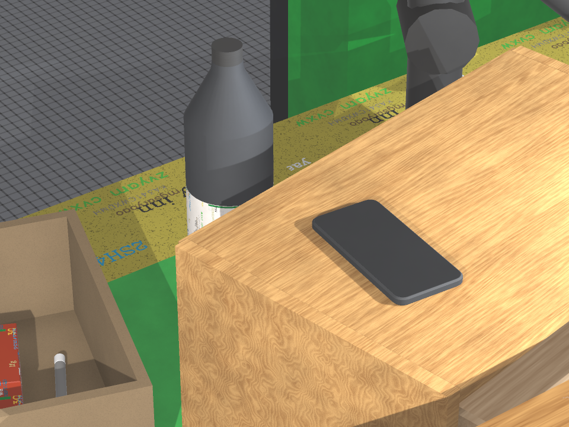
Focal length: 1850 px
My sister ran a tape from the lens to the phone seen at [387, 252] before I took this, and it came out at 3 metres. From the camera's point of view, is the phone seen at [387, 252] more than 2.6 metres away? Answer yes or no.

yes

